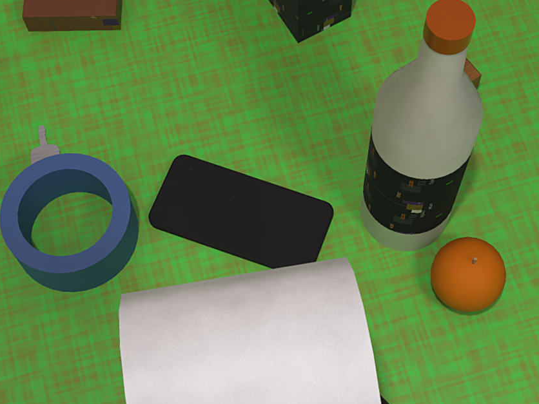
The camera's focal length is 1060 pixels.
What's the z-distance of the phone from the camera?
Roughly 896 mm.
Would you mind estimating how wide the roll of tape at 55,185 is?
Roughly 103 mm.
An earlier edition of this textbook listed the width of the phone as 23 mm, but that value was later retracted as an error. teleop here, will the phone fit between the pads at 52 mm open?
No.
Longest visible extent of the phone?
Roughly 147 mm.
